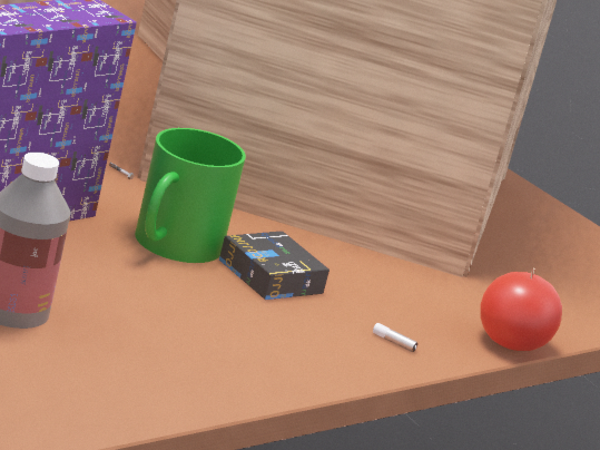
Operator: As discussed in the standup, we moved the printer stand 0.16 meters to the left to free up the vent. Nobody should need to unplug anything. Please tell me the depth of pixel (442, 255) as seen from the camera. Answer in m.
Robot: 2.3 meters
